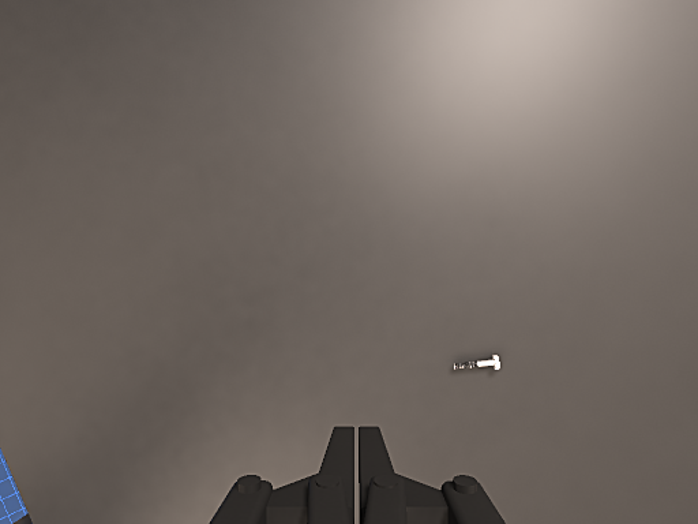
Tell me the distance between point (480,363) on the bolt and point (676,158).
13.8 cm
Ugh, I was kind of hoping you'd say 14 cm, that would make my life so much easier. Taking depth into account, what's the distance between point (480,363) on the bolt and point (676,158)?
13.8 cm
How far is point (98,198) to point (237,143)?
8 cm
